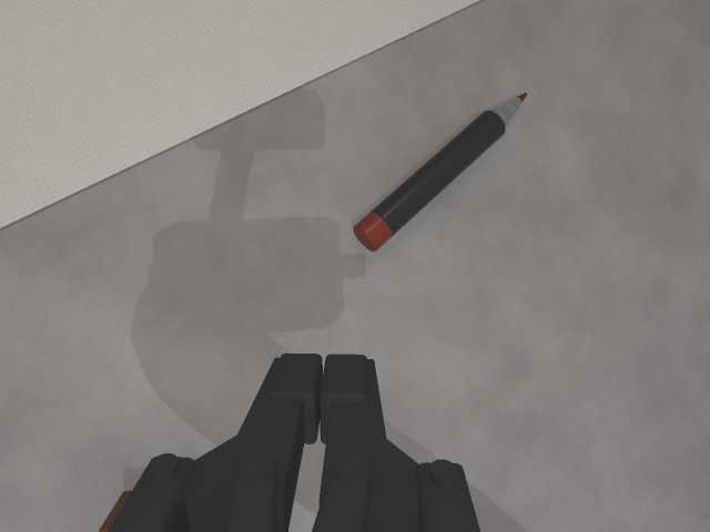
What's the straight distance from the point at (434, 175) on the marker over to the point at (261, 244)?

Roughly 10.1 cm.

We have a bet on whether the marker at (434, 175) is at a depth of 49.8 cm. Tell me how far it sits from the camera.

Roughly 24.2 cm.

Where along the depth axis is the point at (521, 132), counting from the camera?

Roughly 27.8 cm.

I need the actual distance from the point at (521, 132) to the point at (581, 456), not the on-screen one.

Roughly 20.4 cm.

